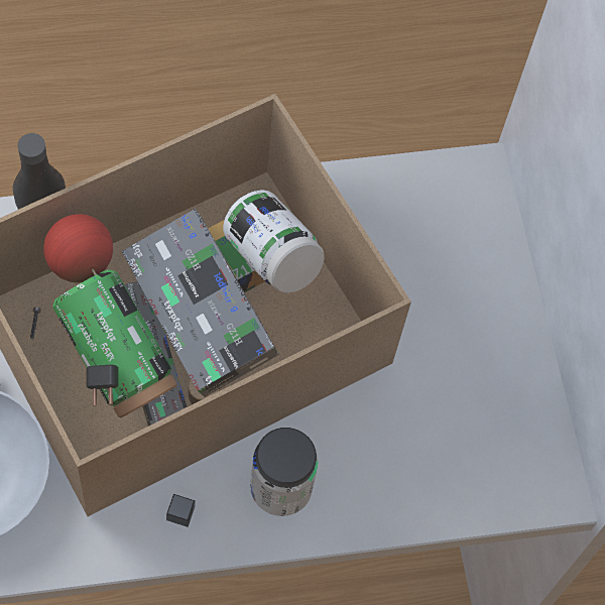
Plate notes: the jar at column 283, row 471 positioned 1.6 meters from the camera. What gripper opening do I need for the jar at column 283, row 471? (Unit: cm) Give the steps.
Depth ≈ 160.0 cm (your figure)
Edges: (253, 468), (315, 475)
Size in the image = √((315 - 253)² + (475 - 468)²) = 62 px
Focal length ≈ 1540 px
Physical size = depth × size in the image / focal length = 160.0 × 62 / 1540 = 6.4 cm
